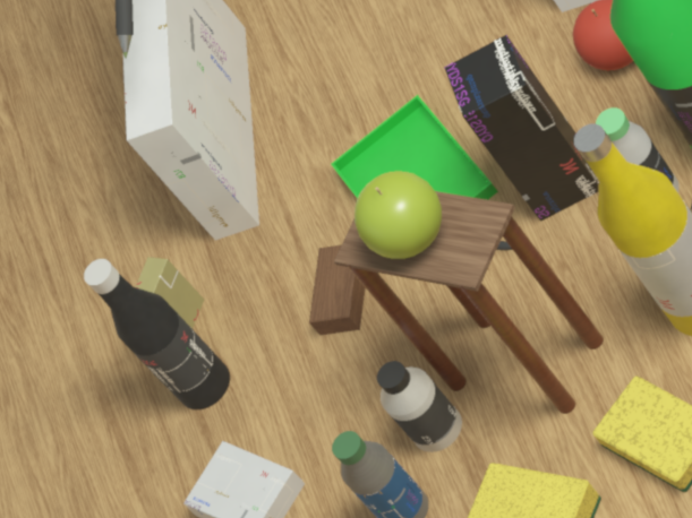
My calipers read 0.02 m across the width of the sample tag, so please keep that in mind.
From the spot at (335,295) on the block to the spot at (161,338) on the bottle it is 0.19 m.
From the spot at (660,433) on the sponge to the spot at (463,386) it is 0.25 m.
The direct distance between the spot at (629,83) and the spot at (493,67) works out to 0.23 m.
